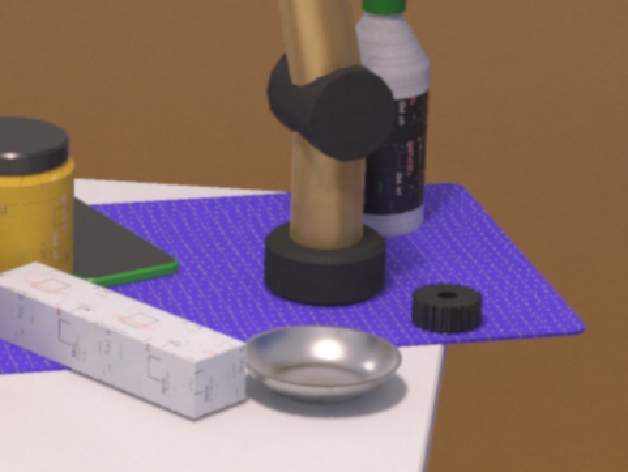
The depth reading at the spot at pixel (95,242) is 8 ft.
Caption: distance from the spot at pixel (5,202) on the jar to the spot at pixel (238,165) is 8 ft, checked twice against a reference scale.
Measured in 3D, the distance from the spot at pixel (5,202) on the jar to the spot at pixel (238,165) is 8 ft.
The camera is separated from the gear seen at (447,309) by 8 ft.
